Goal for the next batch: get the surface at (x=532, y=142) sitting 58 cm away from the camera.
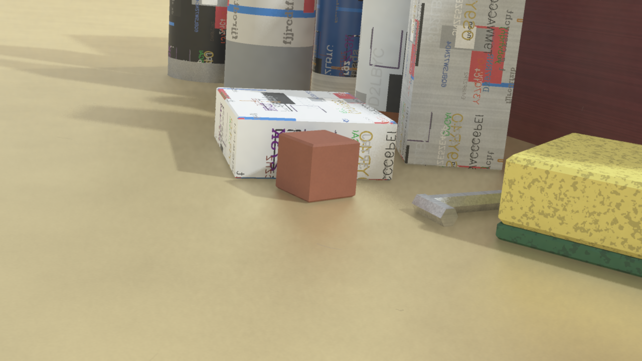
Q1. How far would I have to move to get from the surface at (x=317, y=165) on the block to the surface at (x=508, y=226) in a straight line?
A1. 7.9 cm

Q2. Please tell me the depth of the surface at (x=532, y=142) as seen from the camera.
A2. 47.8 cm

